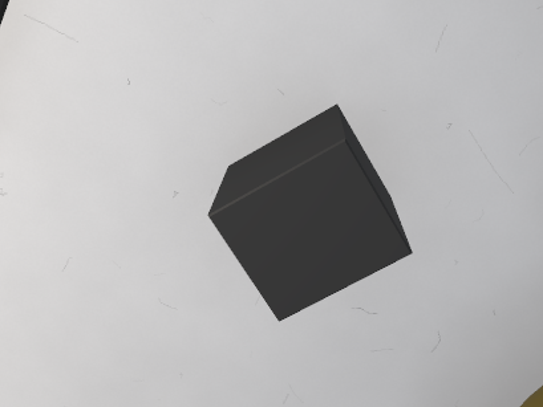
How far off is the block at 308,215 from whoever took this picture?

The depth is 17.1 centimeters.

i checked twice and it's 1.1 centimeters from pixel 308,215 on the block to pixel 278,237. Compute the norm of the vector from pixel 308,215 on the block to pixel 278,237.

1.1 centimeters

